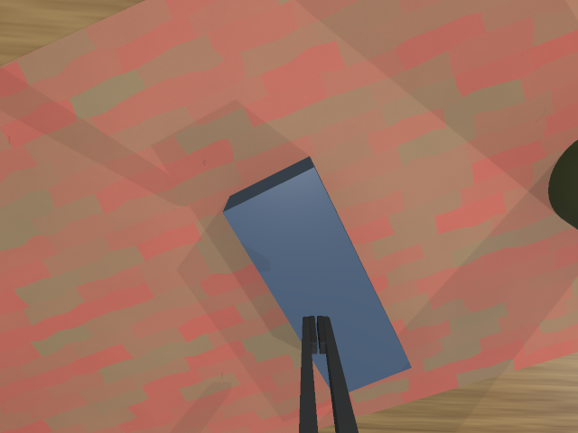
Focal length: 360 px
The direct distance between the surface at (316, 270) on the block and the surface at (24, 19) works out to 15.9 centimeters.
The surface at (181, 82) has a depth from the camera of 15.5 centimeters.
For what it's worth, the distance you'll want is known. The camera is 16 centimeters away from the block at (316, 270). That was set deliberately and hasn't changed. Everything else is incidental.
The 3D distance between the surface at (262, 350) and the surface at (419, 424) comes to 11.4 centimeters.
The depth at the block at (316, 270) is 16 centimeters.
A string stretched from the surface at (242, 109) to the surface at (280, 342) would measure 12.6 centimeters.
